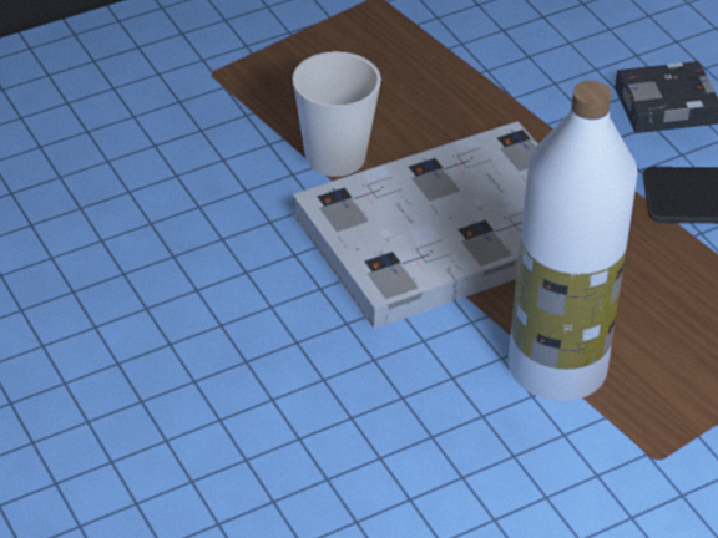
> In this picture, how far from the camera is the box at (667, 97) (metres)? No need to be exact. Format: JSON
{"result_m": 2}
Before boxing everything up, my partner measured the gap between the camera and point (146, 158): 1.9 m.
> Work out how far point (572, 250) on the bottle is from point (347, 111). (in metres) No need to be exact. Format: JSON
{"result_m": 0.3}
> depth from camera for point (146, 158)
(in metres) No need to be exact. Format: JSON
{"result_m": 1.9}
